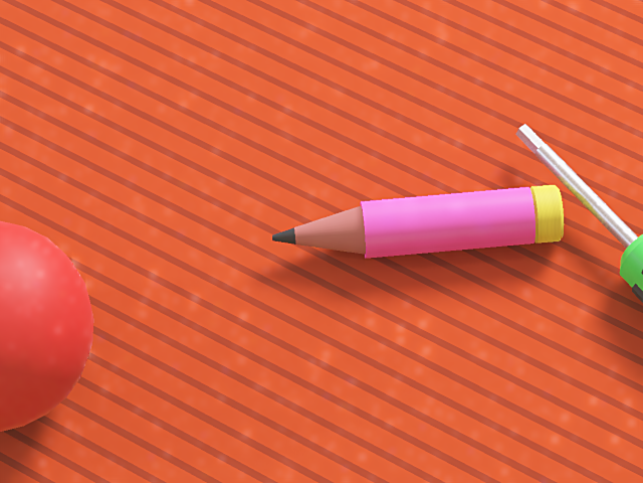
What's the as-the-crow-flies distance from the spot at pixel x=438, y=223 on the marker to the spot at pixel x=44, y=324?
13 centimetres
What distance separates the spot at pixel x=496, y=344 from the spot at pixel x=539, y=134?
8 centimetres
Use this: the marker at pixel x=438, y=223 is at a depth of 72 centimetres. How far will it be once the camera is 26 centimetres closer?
46 centimetres
